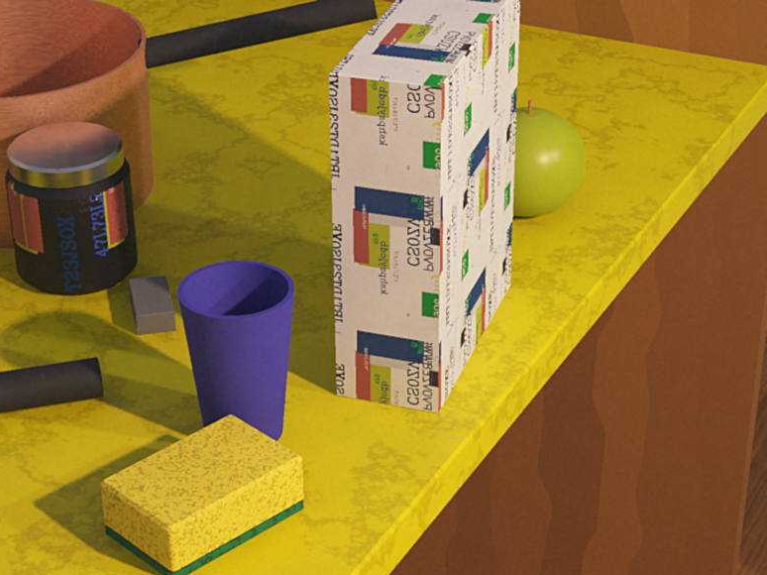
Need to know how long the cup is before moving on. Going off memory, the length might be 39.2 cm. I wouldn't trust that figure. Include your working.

Depth: about 104.7 cm
Edges: (225, 416), (238, 261)
Span in the image = sqrt((238 - 225)^2 + (416 - 261)^2) = 156 px
Focal length: about 1810 px
Real span = depth * span in the image / focal length = 104.7 * 156 / 1810 = 9.0 cm
